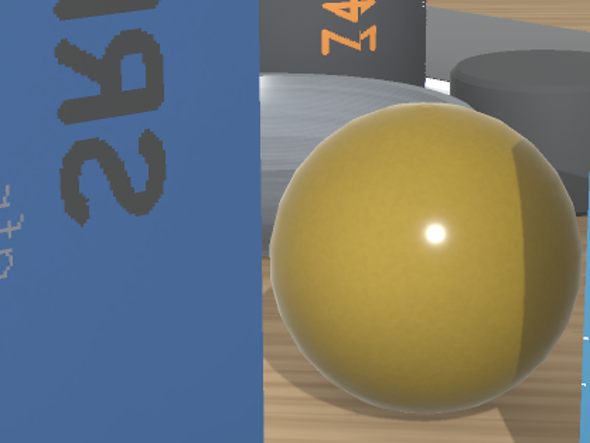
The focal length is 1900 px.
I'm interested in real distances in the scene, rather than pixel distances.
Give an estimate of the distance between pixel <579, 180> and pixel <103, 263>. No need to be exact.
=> The segment joining pixel <579, 180> and pixel <103, 263> has a length of 8 in.
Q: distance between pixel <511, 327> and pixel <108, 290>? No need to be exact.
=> In the real scene, pixel <511, 327> and pixel <108, 290> are separated by 4 in, point to point.
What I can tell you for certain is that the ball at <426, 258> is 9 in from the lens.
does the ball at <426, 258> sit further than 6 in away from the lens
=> yes
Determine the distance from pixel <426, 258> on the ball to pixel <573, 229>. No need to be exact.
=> The segment joining pixel <426, 258> on the ball and pixel <573, 229> has a length of 1 in.
